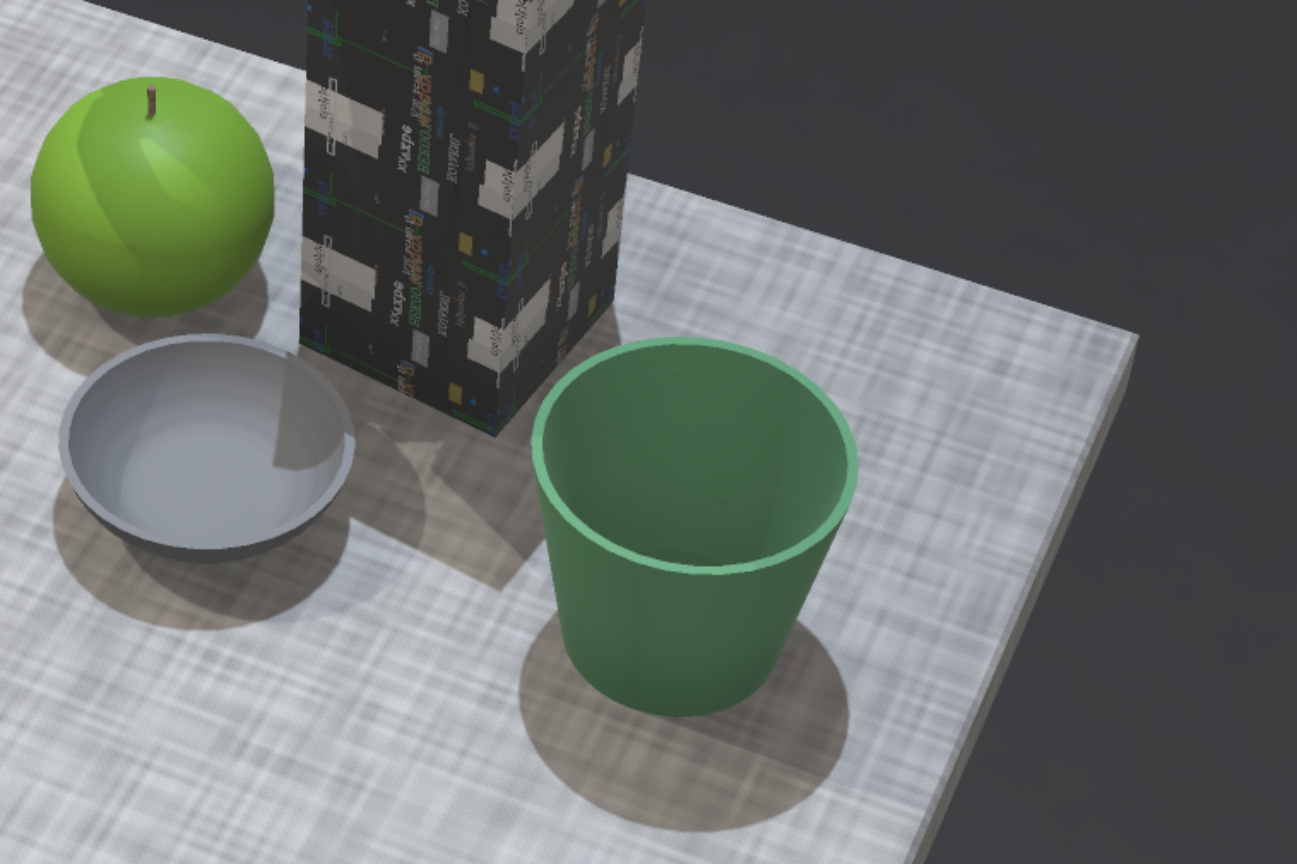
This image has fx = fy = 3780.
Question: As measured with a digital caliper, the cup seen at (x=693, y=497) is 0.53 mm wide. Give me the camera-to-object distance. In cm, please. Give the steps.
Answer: 0.53 mm can't be right, so I'll go by the picture.
Actual size ~ 8.4 cm
Edges: (533, 454), (812, 584)
Size in the image = sqrt((812 - 533)**2 + (584 - 454)**2) = 308 px
Distance from the camera = focal length * actual size / size in the image = 3780 * 8.4 / 308 = 103.1 cm
